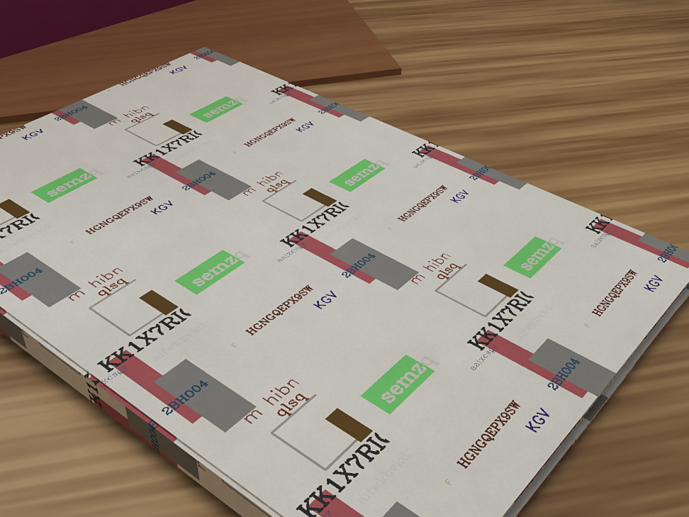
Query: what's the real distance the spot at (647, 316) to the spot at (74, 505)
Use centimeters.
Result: about 15.4 cm
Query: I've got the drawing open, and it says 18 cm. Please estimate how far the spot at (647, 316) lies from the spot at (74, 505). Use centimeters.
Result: 18 cm
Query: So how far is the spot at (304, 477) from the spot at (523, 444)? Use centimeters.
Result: about 6 cm
